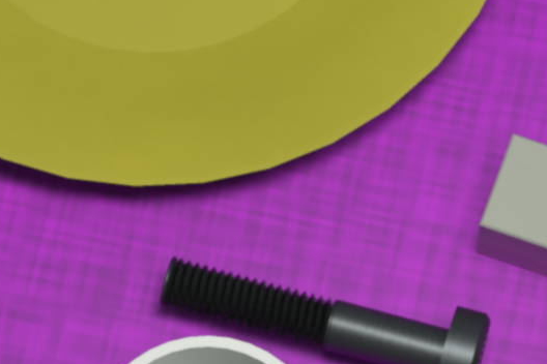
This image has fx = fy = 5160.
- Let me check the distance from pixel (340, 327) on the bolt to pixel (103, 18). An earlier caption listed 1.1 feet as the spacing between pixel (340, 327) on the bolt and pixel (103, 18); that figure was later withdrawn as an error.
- The 3D distance between pixel (340, 327) on the bolt and pixel (103, 18) comes to 0.4 feet.
